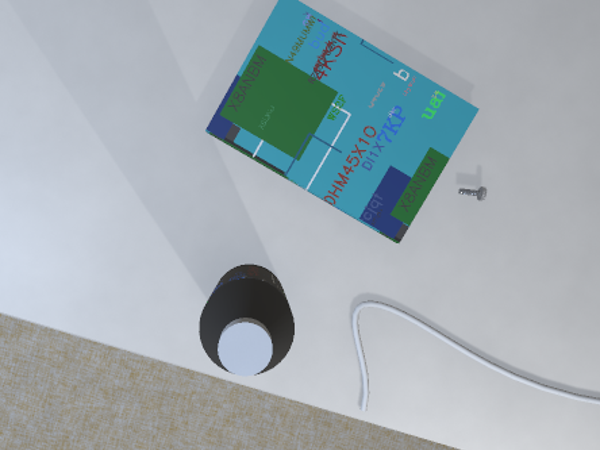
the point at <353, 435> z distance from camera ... 52.5 inches.
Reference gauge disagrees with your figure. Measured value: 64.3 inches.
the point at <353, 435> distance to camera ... 64.3 inches.
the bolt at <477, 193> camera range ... 22.2 inches.
